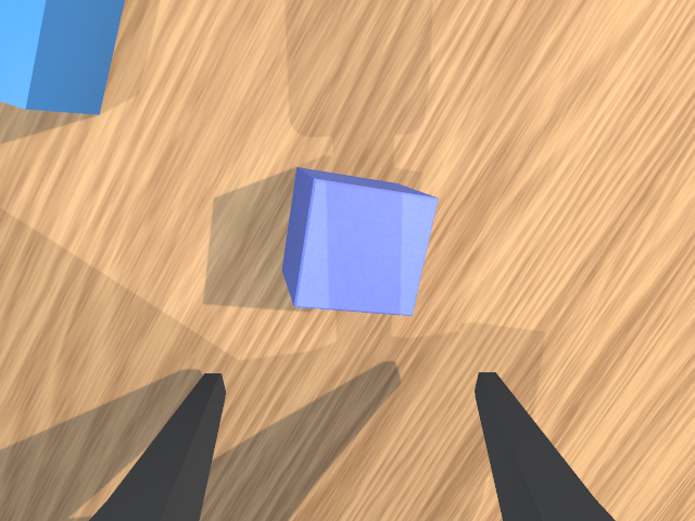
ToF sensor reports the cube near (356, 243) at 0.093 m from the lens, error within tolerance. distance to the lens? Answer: 0.093 m.
